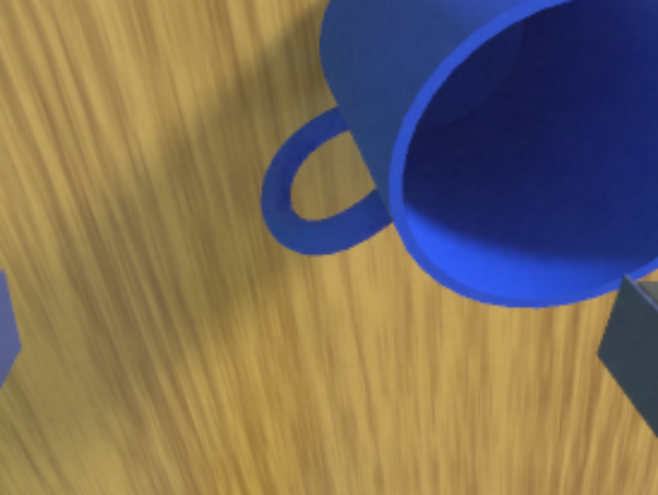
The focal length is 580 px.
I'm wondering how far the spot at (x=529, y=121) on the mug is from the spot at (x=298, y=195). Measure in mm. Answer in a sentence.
The spot at (x=529, y=121) on the mug and the spot at (x=298, y=195) are 96 millimeters apart.

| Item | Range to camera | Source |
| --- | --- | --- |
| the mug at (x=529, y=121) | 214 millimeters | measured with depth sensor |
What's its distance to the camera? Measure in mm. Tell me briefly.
The scene depth at the mug at (x=529, y=121) is 214 millimeters.

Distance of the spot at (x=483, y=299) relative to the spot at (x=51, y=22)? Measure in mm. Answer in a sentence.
From the spot at (x=51, y=22) to the spot at (x=483, y=299) it is 176 millimeters.

